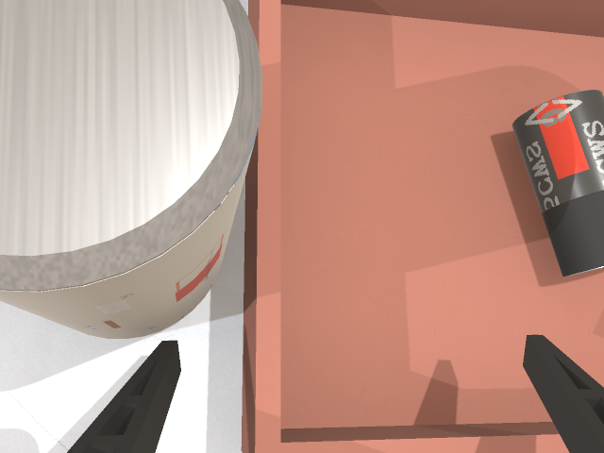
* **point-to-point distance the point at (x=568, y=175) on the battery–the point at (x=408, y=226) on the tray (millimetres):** 58
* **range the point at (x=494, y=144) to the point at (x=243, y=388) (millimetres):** 134
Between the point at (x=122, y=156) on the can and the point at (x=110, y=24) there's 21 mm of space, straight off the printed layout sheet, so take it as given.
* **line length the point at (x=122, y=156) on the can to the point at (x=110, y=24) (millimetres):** 21
